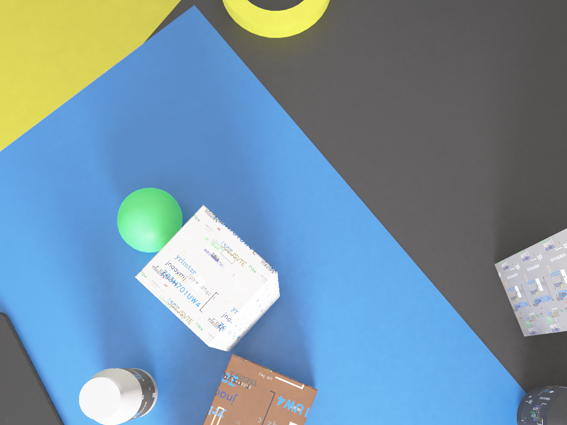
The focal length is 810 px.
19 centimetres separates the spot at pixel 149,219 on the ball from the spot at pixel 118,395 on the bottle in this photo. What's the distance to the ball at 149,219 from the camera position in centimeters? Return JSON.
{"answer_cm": 81}
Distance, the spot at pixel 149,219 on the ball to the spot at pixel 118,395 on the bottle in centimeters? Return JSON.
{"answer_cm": 19}
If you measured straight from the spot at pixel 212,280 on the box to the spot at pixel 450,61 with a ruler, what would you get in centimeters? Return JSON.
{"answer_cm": 43}
